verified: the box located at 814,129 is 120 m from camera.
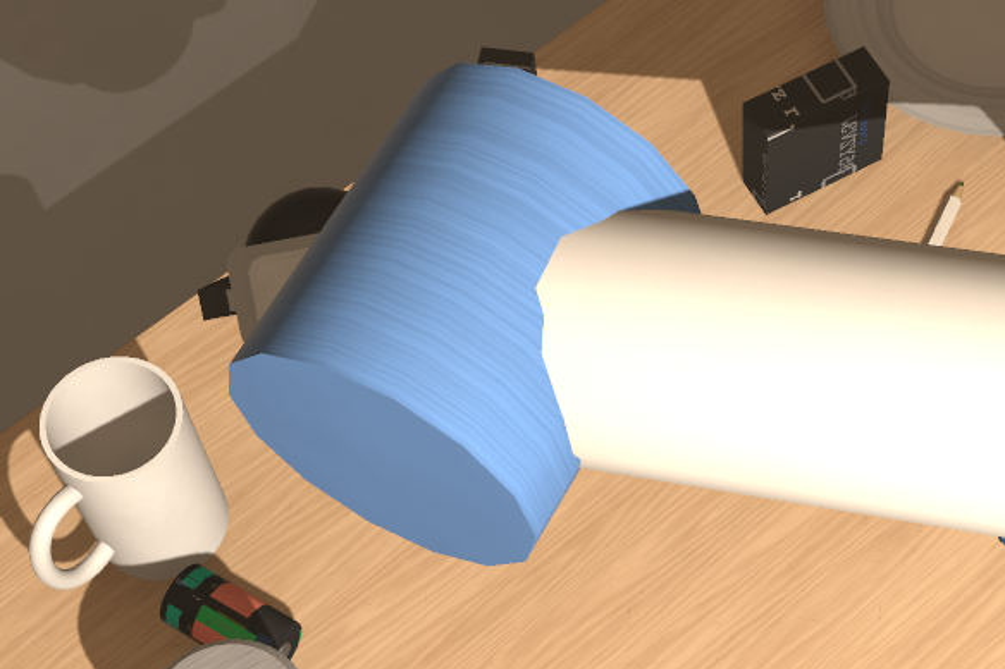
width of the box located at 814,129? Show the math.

120 m can't be right, so I'll go by the picture.
Distance from the camera: about 122.7 cm
Edge pixels: (742, 164), (887, 95)
Size in pixels = sqrt((887 - 742)^2 + (164 - 95)^2) = 161 px
Focal length: about 2310 px
Actual size = distance from the camera * size in pixels / focal length = 122.7 * 161 / 2310 = 8.6 cm
